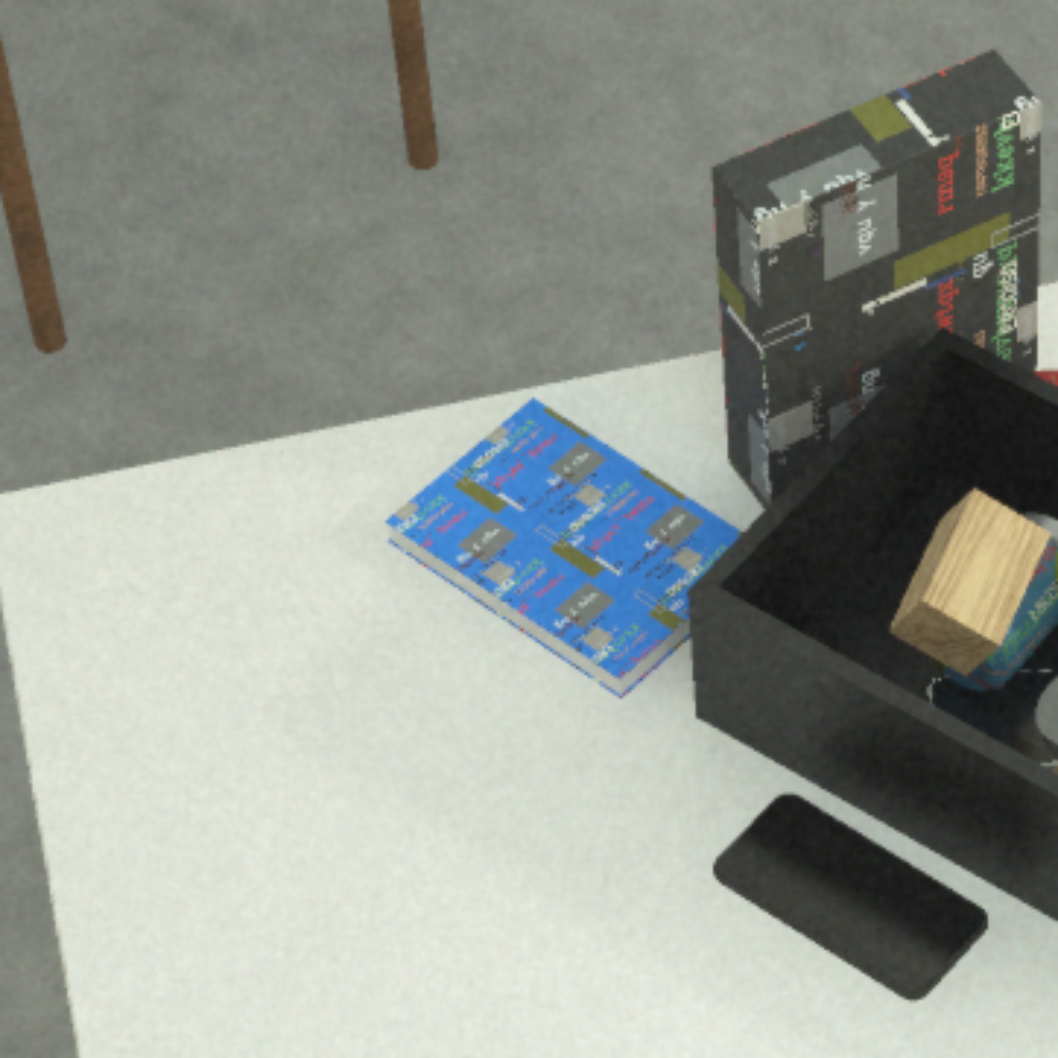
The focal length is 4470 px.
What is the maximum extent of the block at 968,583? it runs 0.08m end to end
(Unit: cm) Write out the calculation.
Physical size ≈ 8.0 cm (given)
No estimate is needed, so the answer is 8.0 cm.
